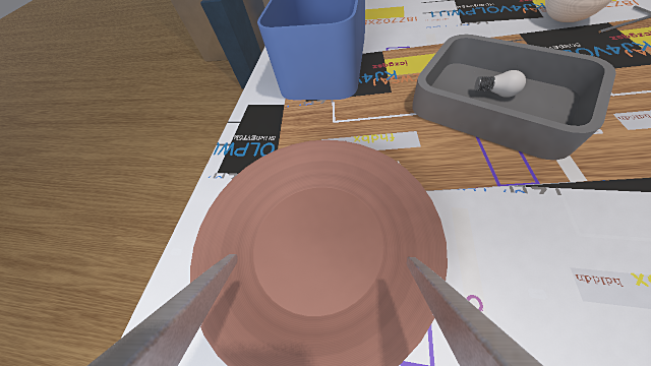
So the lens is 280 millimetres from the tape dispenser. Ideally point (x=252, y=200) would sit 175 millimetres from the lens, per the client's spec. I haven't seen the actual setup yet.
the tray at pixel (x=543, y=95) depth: 247 millimetres.
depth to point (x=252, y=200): 213 millimetres.
